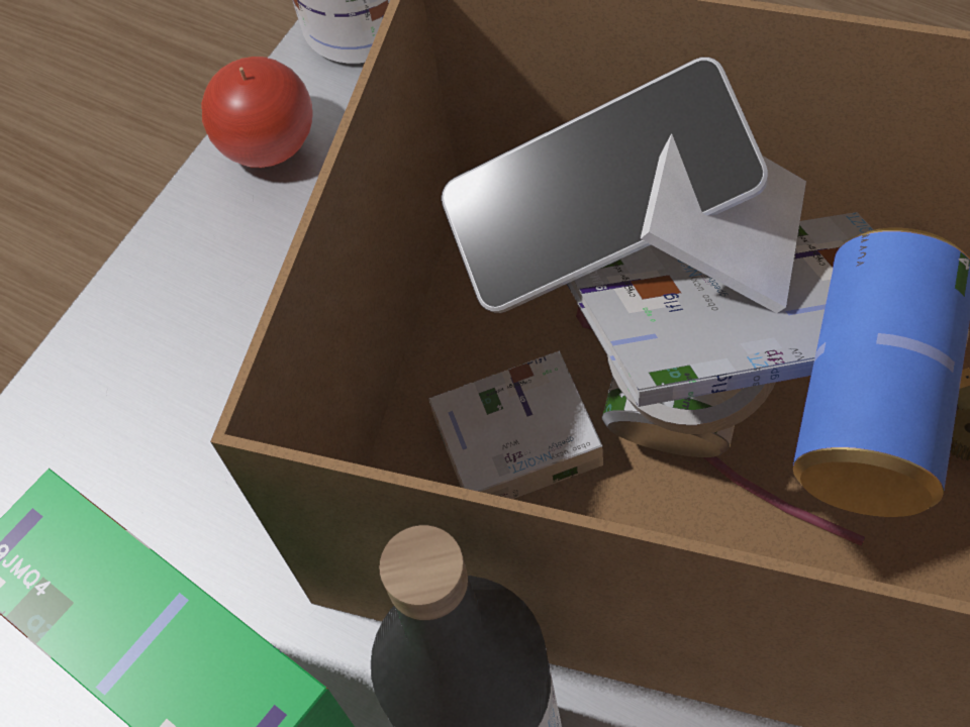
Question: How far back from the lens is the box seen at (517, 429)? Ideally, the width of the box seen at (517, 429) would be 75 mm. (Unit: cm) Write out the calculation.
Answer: True size: about 8.4 cm
Edge pixels: (449, 456), (583, 406)
Size in pixels = sqrt((583 - 449)^2 + (456 - 406)^2) = 143 px
Focal length: about 1410 px
Distance = focal length * true size / size in pixels = 1410 * 8.4 / 143 = 82.8 cm
